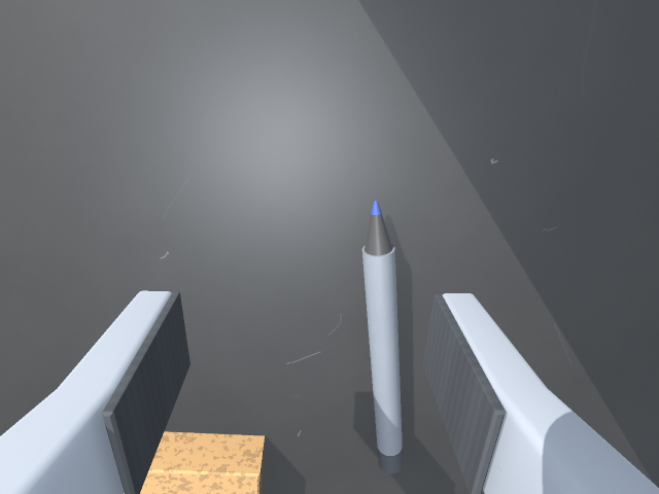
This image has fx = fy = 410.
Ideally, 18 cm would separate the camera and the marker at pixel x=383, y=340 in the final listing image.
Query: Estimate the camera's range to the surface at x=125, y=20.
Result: 11.8 cm
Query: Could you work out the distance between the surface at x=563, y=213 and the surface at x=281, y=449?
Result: 16.7 cm
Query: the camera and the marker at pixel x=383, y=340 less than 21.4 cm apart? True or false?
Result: true
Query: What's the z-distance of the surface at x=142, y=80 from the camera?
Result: 12.6 cm
